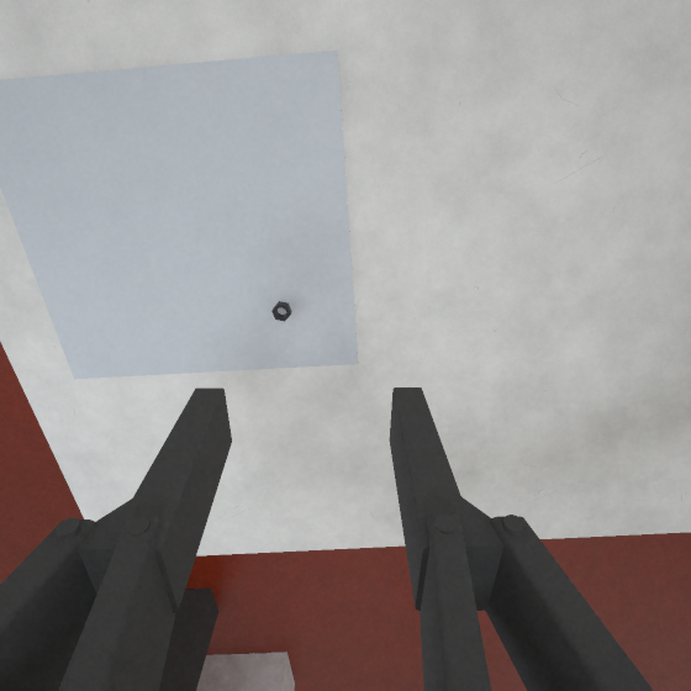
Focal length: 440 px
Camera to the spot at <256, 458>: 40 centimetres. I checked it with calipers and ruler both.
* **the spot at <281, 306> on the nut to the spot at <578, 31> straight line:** 24.9 centimetres
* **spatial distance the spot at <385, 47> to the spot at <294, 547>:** 43 centimetres
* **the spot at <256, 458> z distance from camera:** 40 centimetres
